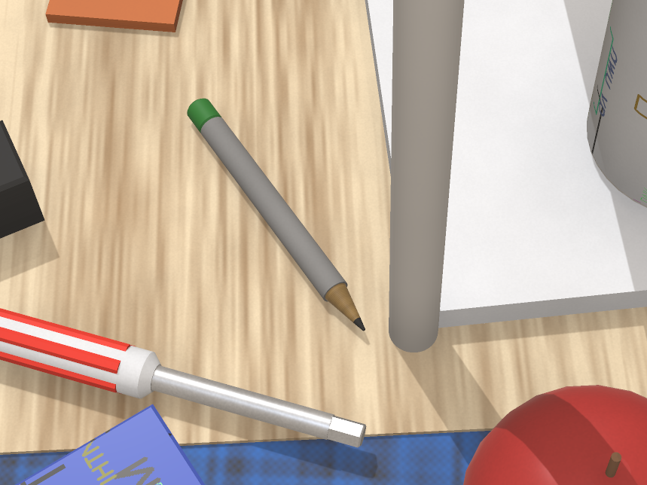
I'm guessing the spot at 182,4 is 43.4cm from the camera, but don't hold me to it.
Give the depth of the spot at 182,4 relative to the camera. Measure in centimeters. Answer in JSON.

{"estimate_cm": 51.4}

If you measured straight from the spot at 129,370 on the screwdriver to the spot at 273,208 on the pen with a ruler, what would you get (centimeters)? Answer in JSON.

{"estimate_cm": 7.4}

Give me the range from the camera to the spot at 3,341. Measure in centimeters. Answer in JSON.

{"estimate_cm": 42.8}

